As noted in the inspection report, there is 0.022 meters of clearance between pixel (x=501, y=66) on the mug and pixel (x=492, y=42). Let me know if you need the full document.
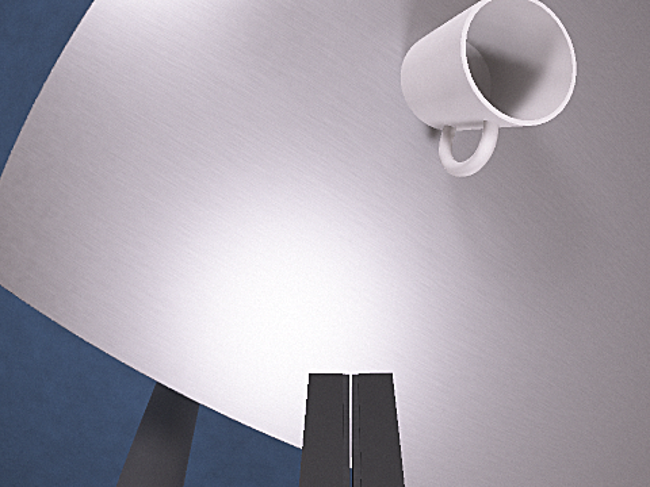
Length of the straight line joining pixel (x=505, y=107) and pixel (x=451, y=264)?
0.138 meters.

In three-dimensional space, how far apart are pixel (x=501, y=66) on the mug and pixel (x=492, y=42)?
0.022 meters.

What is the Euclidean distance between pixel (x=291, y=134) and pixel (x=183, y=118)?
0.083 meters.

